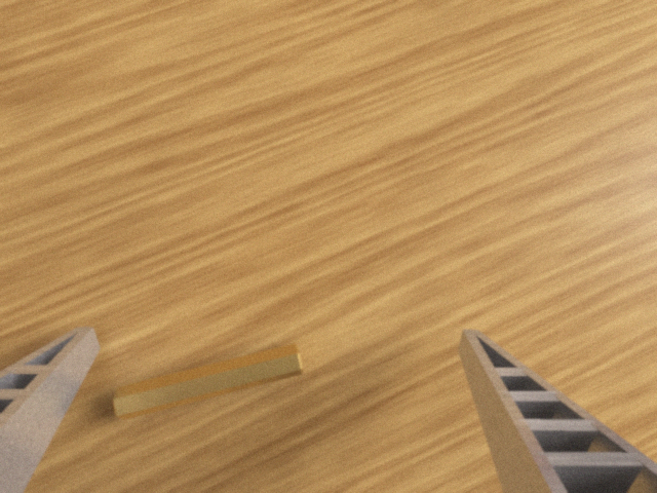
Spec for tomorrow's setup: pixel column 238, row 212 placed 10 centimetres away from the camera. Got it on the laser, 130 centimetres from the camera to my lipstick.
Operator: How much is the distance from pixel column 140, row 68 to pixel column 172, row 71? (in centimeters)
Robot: Approx. 0.9 cm
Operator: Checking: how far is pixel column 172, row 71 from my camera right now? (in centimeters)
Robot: Approx. 11.4 cm
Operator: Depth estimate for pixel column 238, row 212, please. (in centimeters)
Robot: Approx. 11.2 cm
